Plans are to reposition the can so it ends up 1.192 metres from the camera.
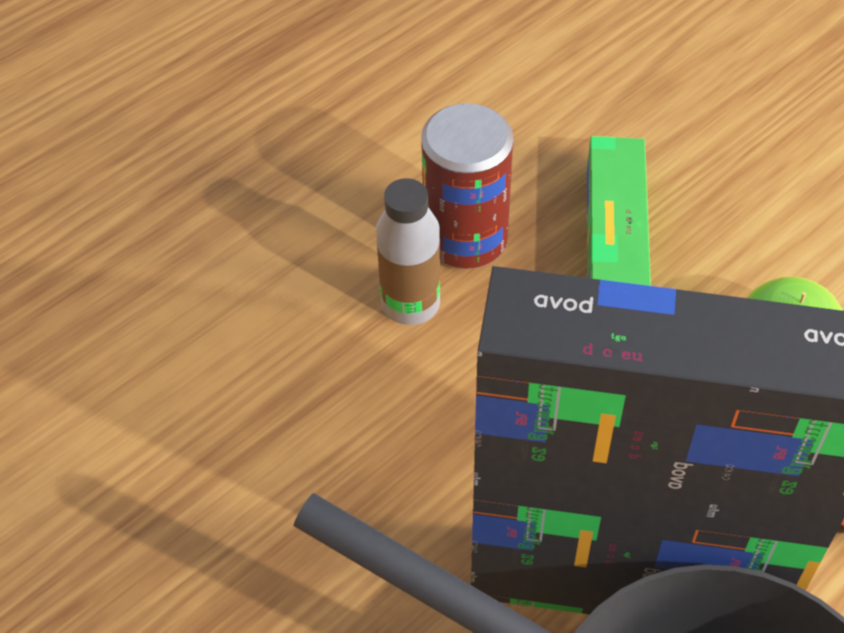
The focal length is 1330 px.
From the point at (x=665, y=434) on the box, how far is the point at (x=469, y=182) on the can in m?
0.327
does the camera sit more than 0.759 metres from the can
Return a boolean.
true
